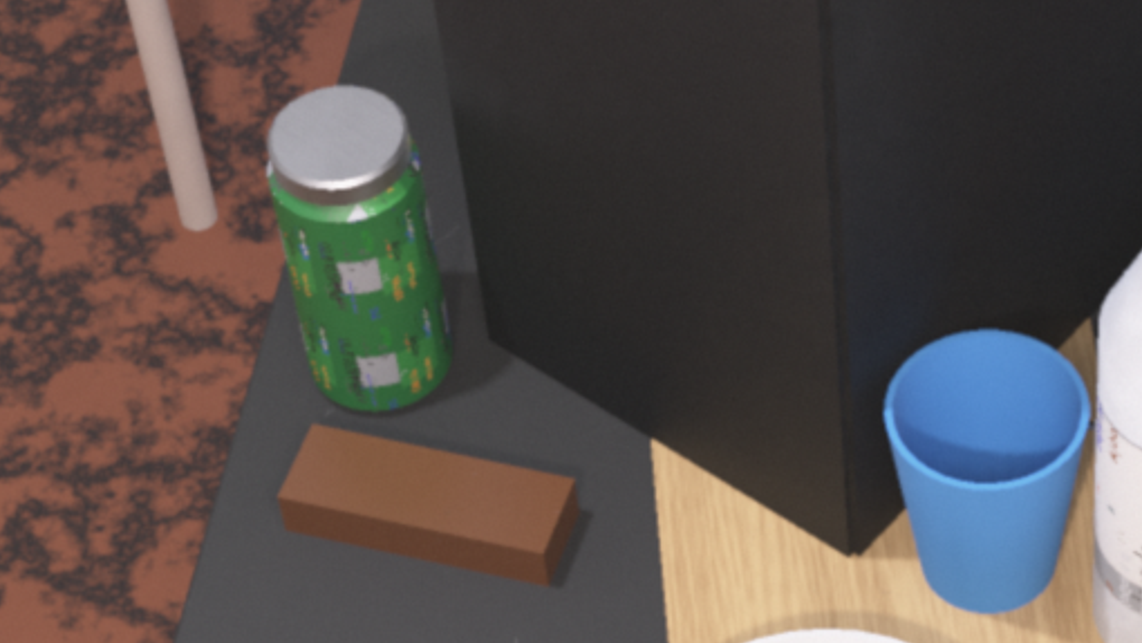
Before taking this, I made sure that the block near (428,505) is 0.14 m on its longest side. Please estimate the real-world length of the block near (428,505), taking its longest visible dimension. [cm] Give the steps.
Physical span = 14.0 cm (as stated)
Answer: 14.0 cm
